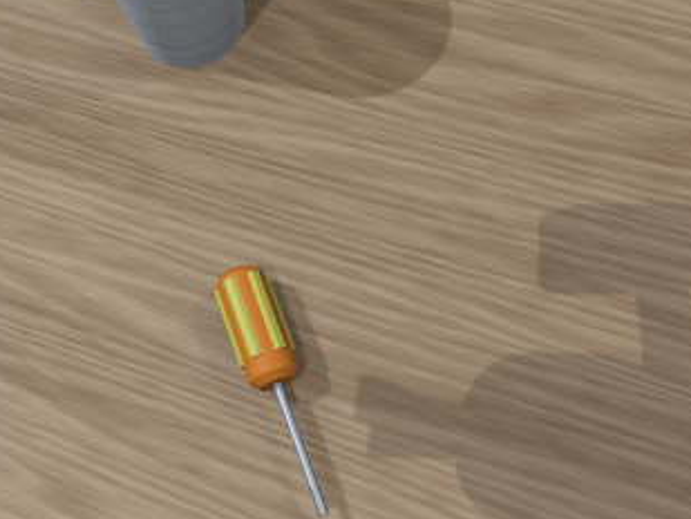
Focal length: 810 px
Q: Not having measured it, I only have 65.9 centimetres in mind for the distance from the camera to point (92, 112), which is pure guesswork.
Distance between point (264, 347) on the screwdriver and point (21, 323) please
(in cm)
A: 10.7 centimetres
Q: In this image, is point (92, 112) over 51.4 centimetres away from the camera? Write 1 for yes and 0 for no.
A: 0
